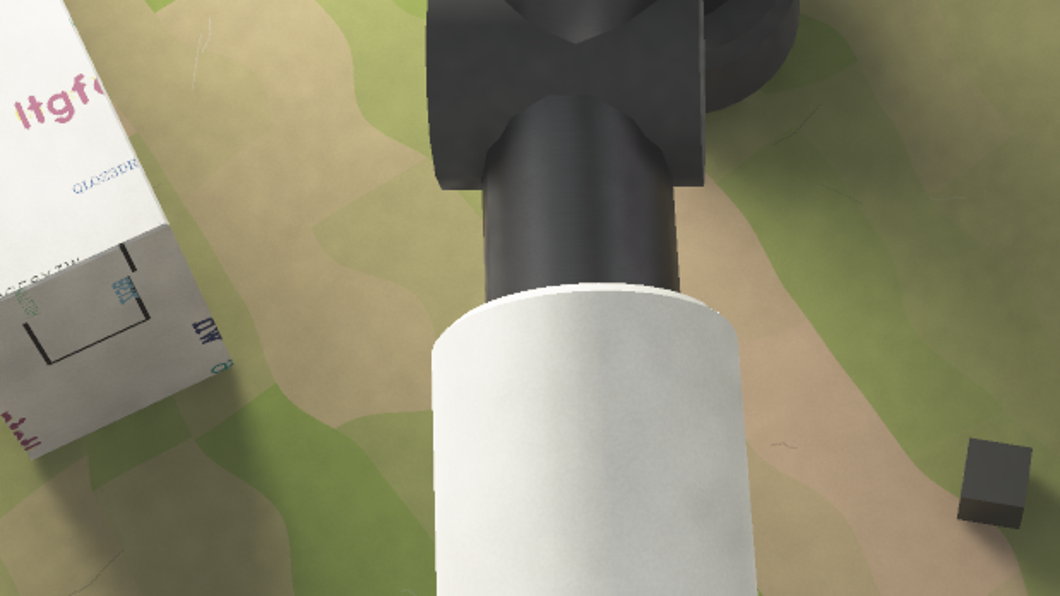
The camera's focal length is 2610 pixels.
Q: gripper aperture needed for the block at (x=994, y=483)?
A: 0.7 inches
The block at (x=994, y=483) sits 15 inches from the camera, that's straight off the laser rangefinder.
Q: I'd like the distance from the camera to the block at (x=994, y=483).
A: 15 inches
